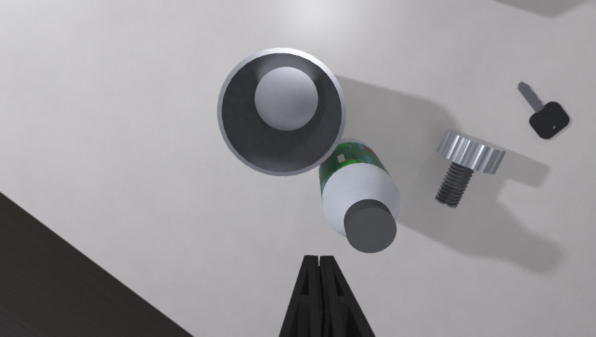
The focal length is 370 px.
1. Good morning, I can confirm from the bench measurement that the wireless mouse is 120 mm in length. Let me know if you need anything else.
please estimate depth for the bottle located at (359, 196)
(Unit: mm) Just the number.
233
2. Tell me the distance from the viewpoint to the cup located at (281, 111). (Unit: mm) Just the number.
317
